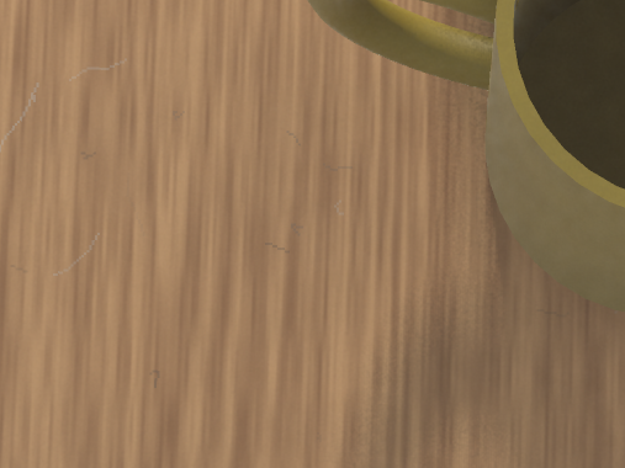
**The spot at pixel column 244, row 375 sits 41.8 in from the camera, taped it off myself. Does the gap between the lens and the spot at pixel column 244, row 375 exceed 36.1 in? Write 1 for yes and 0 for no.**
1

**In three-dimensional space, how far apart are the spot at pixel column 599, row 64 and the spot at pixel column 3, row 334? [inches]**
It comes to 6.4 in.

